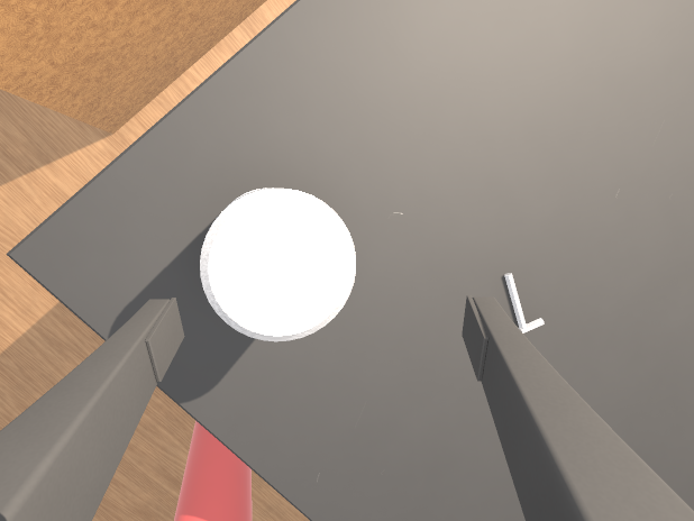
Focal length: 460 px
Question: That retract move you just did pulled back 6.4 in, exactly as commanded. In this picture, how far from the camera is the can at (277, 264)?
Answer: roughly 8.5 in

